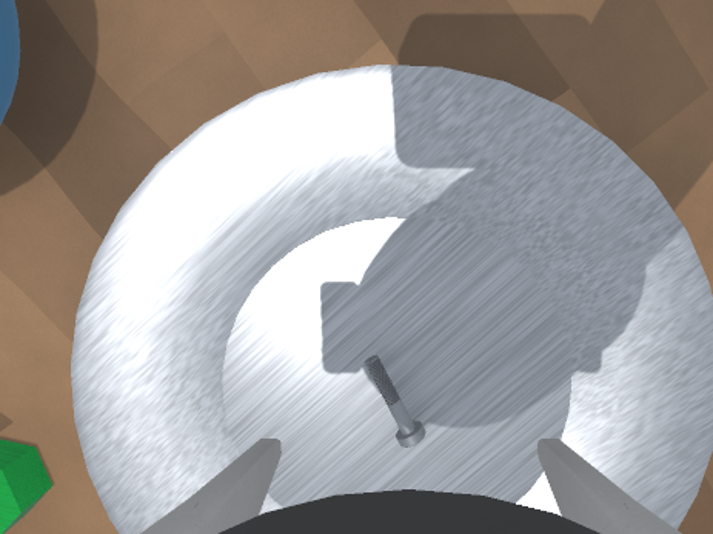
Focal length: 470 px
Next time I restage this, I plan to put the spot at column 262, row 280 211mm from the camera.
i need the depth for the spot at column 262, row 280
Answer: 184mm
